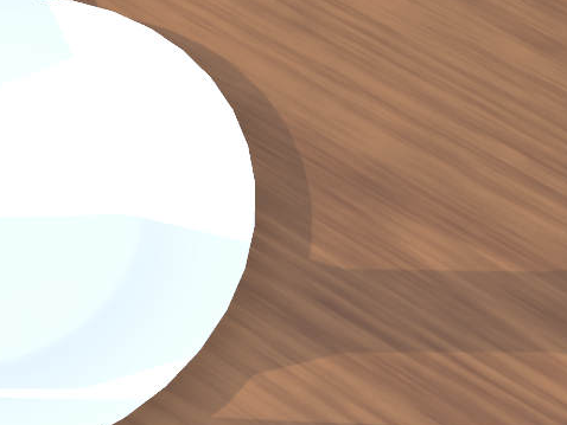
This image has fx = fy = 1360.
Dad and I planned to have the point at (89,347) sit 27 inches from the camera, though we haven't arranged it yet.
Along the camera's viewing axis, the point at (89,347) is 24 inches out.
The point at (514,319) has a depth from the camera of 24 inches.
